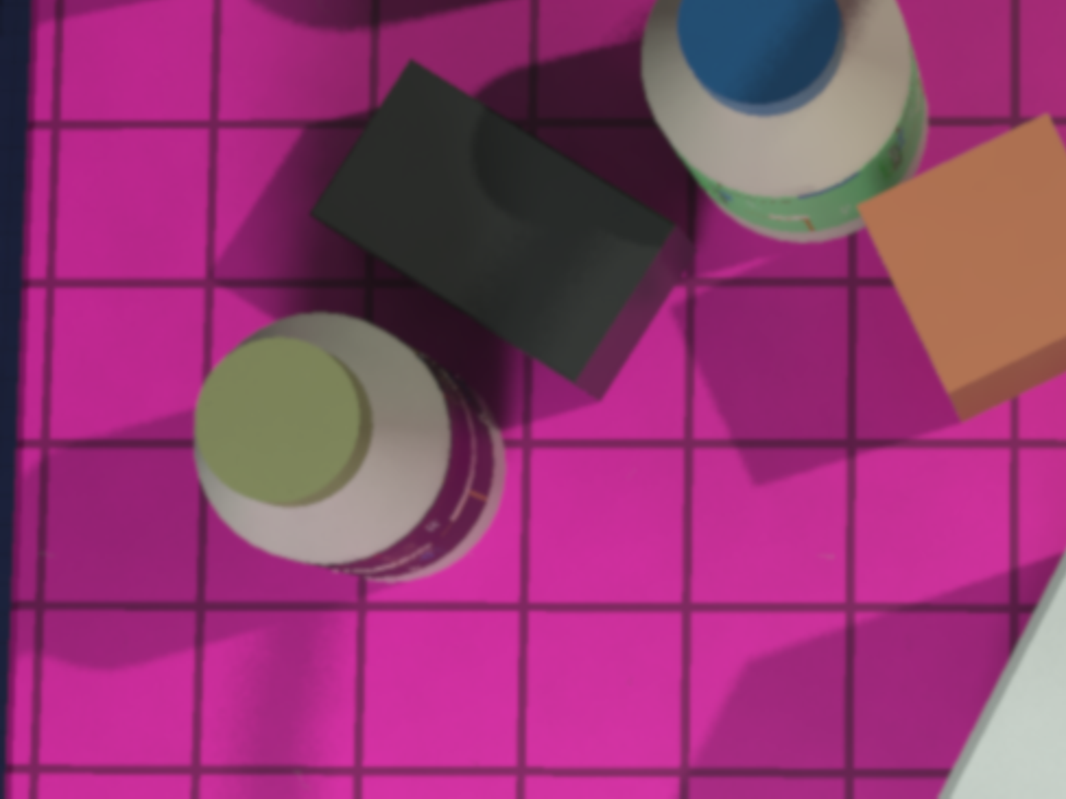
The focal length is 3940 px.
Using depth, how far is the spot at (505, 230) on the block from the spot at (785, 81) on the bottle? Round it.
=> roughly 9 cm
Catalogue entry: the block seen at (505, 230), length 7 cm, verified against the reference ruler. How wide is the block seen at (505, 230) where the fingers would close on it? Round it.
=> roughly 4 cm
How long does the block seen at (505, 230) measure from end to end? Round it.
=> 7 cm
